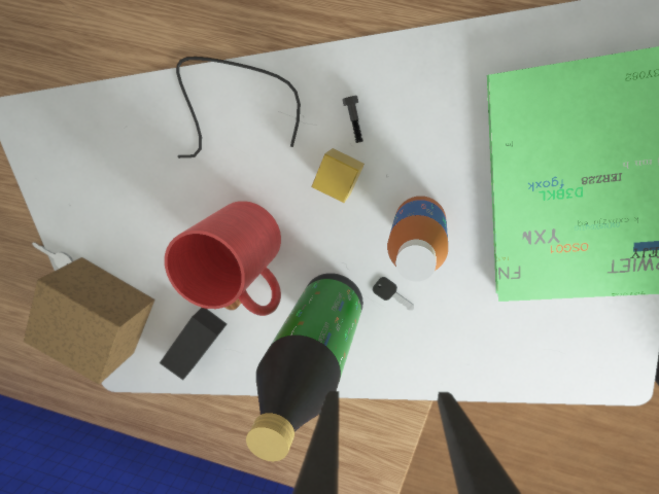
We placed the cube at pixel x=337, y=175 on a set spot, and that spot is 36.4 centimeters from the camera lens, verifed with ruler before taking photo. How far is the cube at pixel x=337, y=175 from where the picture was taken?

36.4 centimeters

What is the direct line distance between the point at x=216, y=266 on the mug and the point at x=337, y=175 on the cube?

About 16.3 centimeters

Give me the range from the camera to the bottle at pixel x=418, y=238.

About 31.1 centimeters

